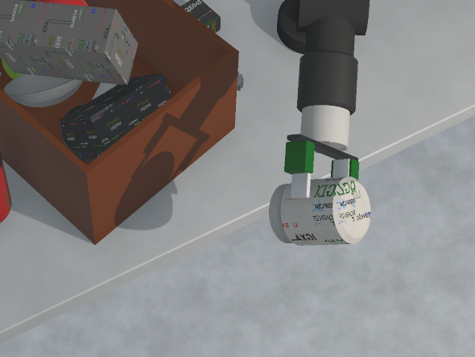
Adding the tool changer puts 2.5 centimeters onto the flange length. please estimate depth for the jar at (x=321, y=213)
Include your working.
Actual size ≈ 7.3 cm
Opposite edges: (318, 179), (321, 244)
Apparent size = √((321 − 318)² + (244 − 179)²) = 65 px
Focal length ≈ 1230 px
Distance from the camera = focal length × actual size ÷ apparent size = 1230 × 7.3 ÷ 65 = 138.1 cm
